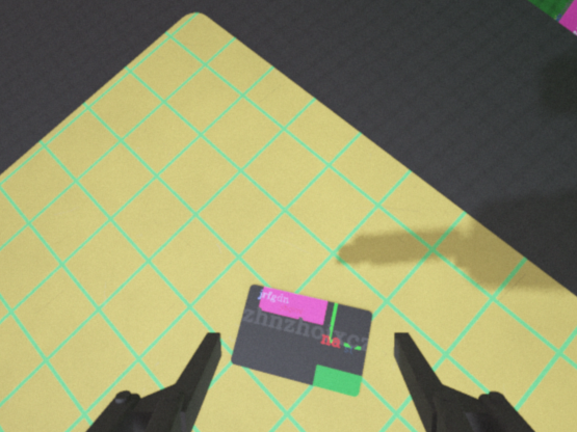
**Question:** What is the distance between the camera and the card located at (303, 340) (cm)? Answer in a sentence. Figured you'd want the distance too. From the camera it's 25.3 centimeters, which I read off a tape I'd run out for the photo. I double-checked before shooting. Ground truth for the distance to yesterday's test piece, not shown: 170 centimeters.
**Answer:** The answer is 25.3cm.

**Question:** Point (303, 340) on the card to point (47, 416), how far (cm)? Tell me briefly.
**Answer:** 17.9cm

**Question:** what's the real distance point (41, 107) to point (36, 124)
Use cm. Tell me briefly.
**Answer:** Straight line: 1.7cm.

